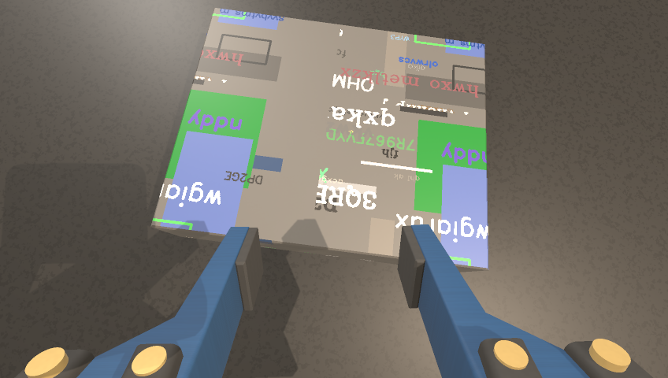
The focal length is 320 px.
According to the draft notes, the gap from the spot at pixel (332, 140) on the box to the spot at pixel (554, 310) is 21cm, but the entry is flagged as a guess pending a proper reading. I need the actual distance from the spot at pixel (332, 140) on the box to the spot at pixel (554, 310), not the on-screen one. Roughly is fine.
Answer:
15cm
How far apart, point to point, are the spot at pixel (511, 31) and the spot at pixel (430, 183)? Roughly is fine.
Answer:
15cm
